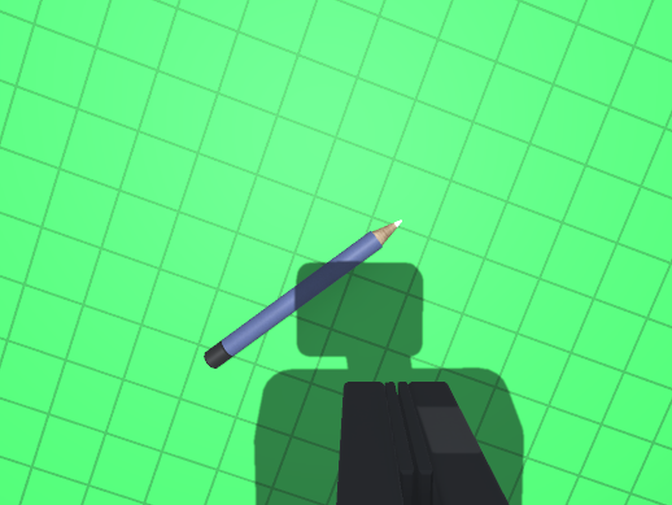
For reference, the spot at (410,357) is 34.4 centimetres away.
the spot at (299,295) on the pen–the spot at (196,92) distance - 15.5 centimetres.
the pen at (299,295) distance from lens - 32.5 centimetres.
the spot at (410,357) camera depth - 34.4 centimetres.
